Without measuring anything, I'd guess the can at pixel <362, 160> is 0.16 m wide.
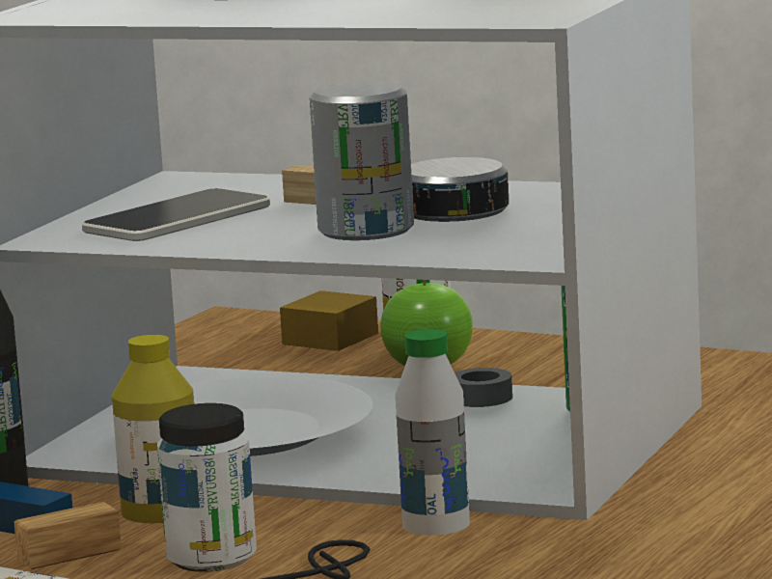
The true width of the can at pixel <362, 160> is 0.07 m.
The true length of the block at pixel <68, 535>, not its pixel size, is 0.07 m.
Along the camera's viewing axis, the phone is 2.26 m out.
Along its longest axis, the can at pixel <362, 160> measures 0.12 m.
